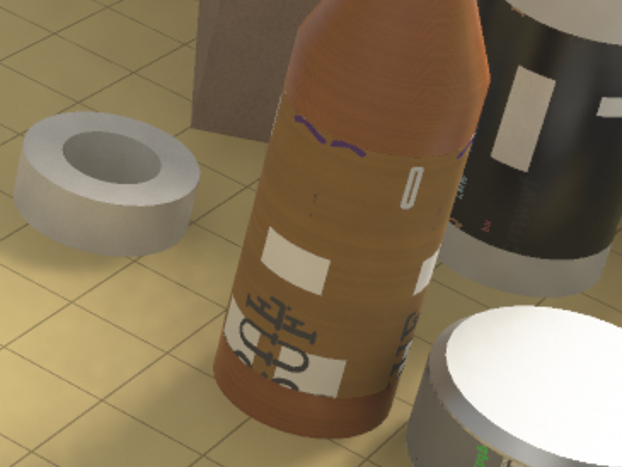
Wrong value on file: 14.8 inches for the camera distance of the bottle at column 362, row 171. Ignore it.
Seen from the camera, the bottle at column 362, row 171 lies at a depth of 26.1 inches.
